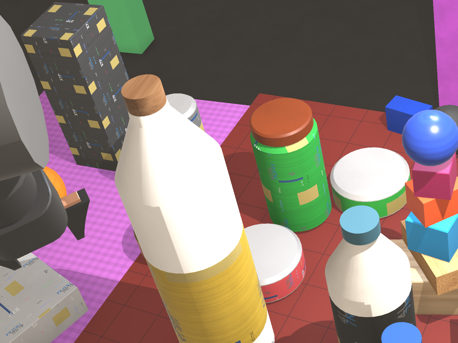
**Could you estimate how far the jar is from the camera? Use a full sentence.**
The camera sees the jar at a depth of 83.9 cm.

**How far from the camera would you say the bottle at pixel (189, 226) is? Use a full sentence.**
The distance from the camera to the bottle at pixel (189, 226) is 65.1 cm.

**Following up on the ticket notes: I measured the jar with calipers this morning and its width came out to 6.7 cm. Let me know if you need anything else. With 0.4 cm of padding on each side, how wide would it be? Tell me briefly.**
It works out to 7.5 cm.

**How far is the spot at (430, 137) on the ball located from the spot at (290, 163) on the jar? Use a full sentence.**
Measured point to point, the spot at (430, 137) on the ball and the spot at (290, 163) on the jar are 20.3 cm apart.

